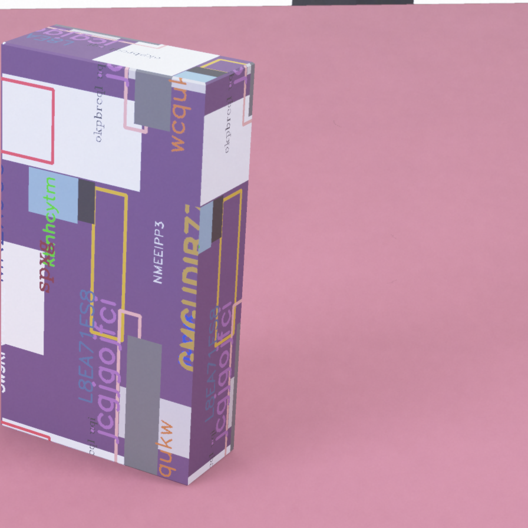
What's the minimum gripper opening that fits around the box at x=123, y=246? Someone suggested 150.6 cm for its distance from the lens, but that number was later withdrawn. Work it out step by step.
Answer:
Distance from the camera ≈ 72.0 cm
Edges: (1, 248), (243, 261)
Span in the image = sqrt((243 - 1)^2 + (261 - 248)^2) = 242 px
Focal length ≈ 1780 px
Real span = distance from the camera * span in the image / focal length = 72.0 * 242 / 1780 = 9.8 cm
